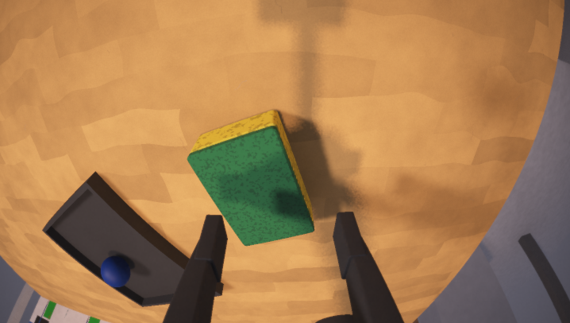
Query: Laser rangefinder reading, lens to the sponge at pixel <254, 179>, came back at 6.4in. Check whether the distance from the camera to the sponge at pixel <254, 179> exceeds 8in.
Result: Nope
